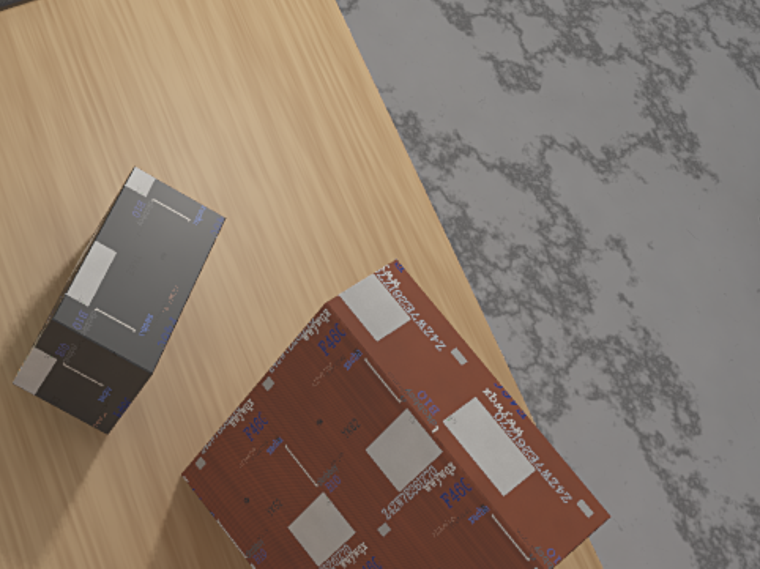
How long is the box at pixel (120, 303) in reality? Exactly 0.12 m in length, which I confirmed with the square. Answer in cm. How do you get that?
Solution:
Real size ~ 12.0 cm (as stated)
So the length is 12.0 cm.
